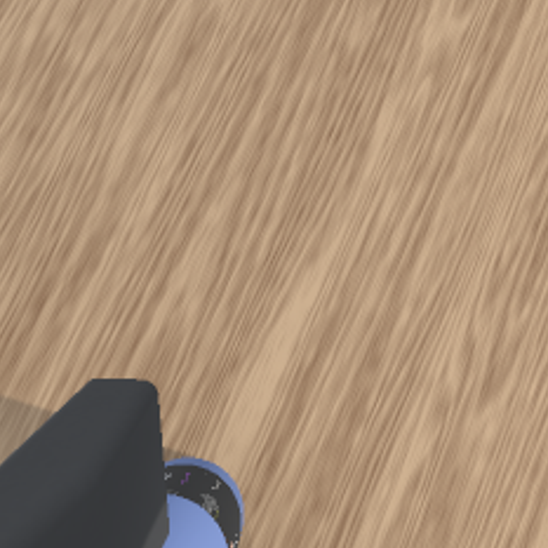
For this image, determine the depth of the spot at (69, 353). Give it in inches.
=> 12 inches
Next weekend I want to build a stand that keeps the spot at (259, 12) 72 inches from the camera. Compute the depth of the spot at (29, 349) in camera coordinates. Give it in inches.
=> 12 inches
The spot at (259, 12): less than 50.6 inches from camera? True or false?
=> true
